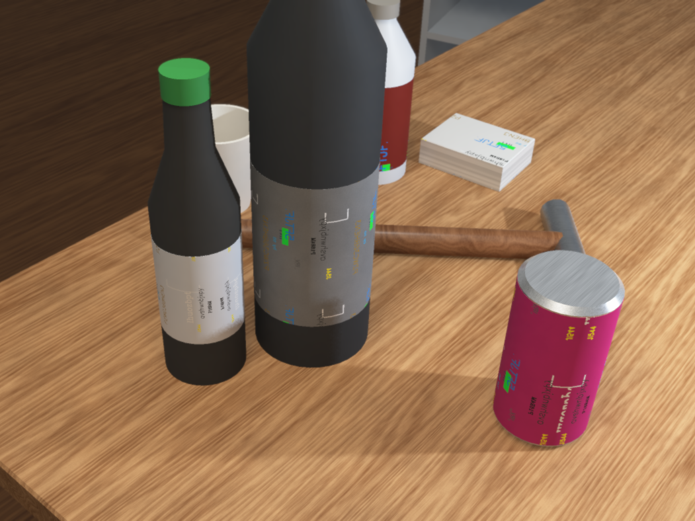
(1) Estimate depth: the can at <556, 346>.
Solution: 54.3 centimeters
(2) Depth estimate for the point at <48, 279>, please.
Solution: 72.5 centimeters
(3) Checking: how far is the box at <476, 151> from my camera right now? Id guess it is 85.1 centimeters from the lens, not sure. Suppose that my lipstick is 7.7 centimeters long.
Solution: 86.7 centimeters
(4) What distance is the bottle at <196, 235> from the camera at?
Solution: 55.6 centimeters
